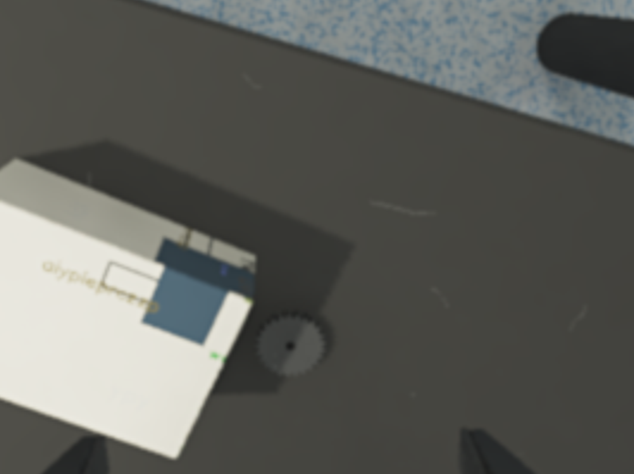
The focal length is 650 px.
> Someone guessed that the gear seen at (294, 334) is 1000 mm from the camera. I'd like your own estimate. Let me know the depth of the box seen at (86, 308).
It's 325 mm away.
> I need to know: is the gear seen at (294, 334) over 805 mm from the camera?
no
